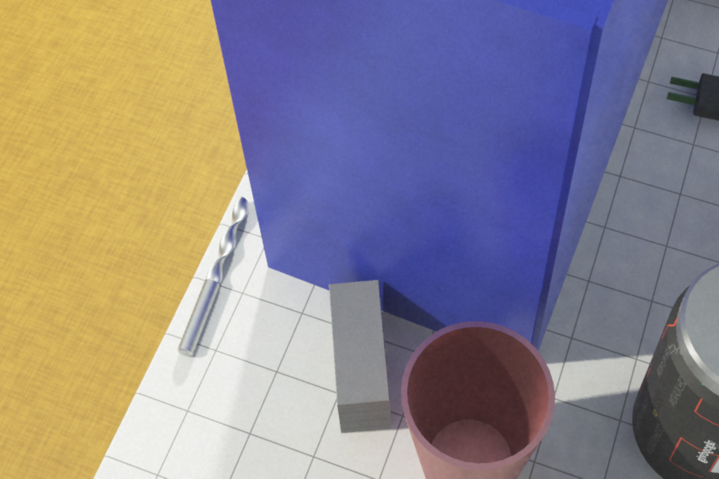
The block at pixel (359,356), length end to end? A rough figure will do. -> around 8cm
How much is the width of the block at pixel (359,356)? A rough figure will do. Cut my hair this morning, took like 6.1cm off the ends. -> around 3cm
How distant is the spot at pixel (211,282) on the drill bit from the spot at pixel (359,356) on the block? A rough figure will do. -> around 11cm
